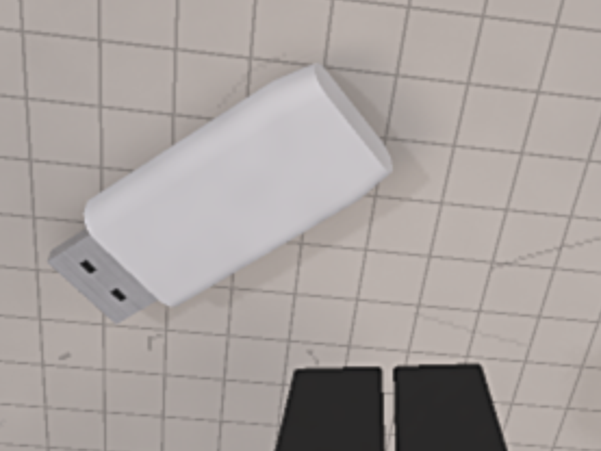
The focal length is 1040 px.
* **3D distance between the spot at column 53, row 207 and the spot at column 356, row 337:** 5 centimetres
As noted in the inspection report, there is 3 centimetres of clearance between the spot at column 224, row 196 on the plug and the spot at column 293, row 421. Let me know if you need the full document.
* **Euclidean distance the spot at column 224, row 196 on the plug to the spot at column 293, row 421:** 3 centimetres
